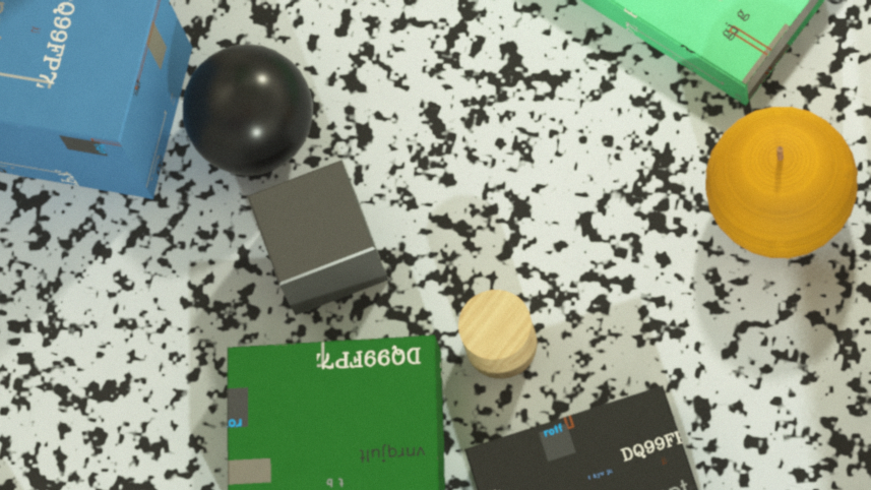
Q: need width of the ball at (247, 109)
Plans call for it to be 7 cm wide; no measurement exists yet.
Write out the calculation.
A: Distance from the camera ≈ 134.8 cm
Edges: (201, 63), (294, 156)
Size in pixels = √((294 - 201)² + (156 - 63)²) = 132 px
Focal length ≈ 3140 px
True size = distance from the camera · size in pixels / focal length = 134.8 · 132 / 3140 = 5.7 cm
